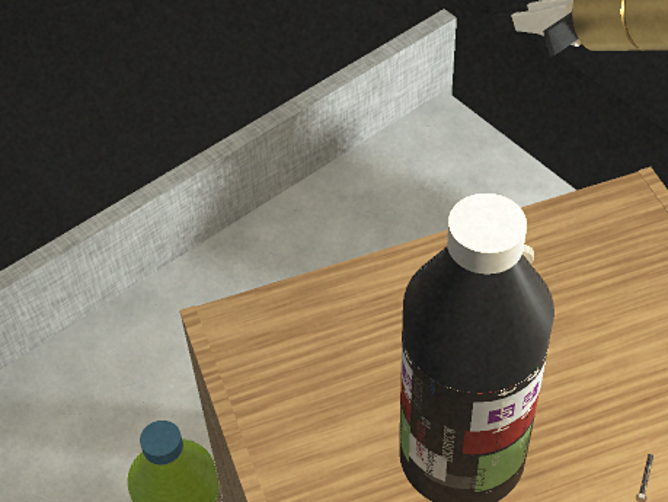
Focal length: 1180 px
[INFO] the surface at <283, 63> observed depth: 109.3 inches
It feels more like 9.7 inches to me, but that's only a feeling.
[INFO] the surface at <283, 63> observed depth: 109.3 inches
